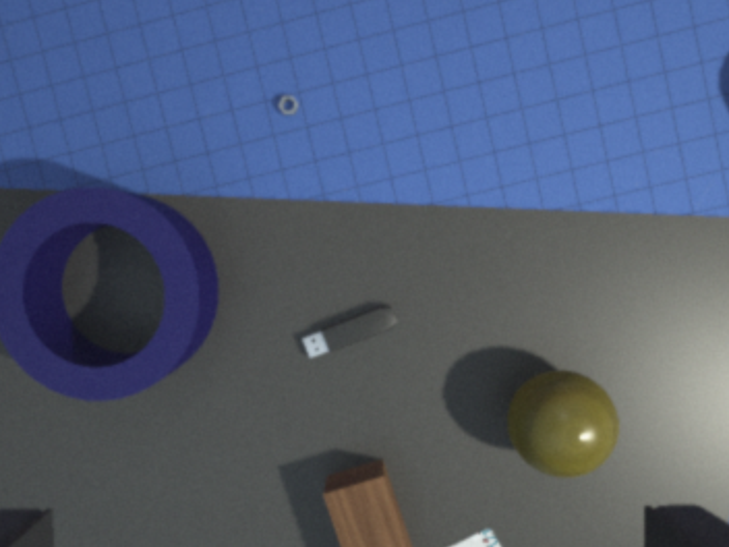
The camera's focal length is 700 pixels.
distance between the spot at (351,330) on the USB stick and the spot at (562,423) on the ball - 123 mm
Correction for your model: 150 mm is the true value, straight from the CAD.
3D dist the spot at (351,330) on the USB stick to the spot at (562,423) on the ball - 150 mm
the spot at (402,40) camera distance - 489 mm
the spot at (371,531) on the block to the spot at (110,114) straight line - 340 mm
